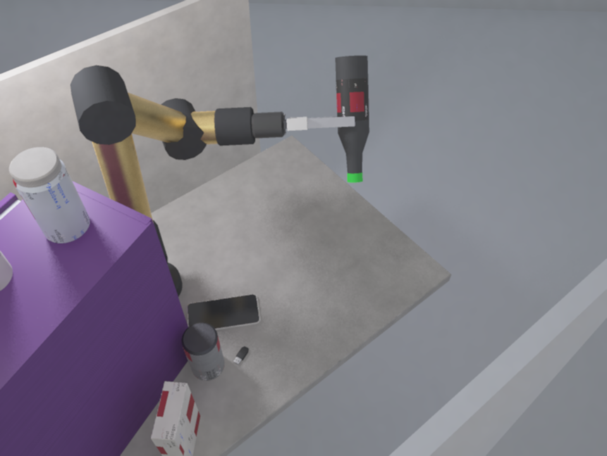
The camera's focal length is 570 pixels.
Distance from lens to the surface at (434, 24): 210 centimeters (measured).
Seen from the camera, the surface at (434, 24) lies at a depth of 210 centimeters.
